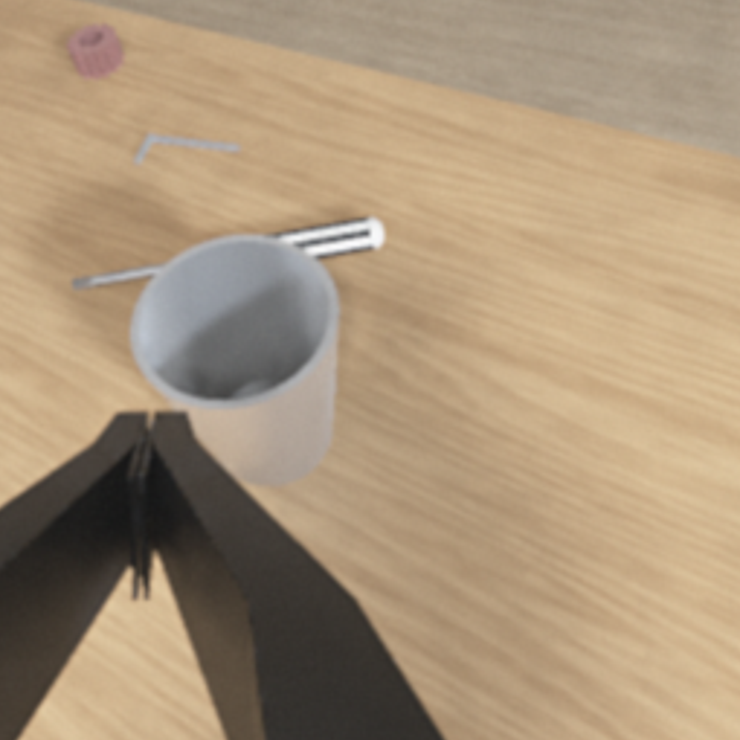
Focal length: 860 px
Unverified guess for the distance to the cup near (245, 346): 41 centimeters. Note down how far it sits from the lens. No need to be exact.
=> 34 centimeters
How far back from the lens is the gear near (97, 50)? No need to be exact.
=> 47 centimeters
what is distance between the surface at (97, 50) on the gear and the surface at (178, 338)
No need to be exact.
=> 25 centimeters
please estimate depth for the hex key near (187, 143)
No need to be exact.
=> 44 centimeters
